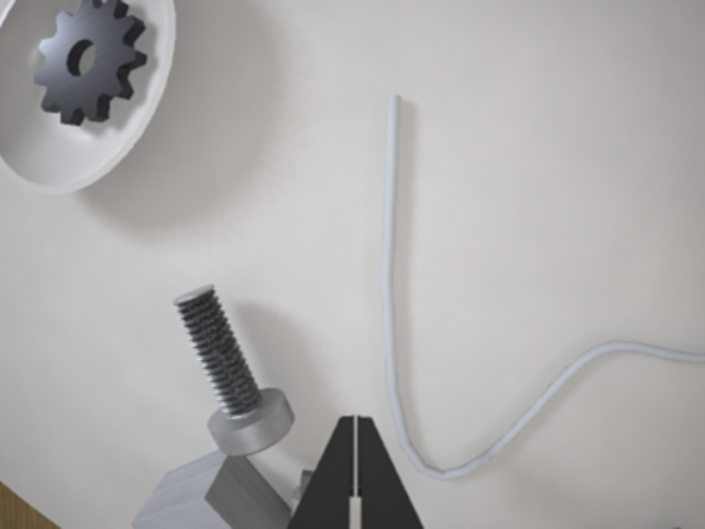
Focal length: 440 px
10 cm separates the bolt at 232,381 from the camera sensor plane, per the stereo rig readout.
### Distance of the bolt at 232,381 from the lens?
10 cm

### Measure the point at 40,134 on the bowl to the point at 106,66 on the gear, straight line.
3.2 cm

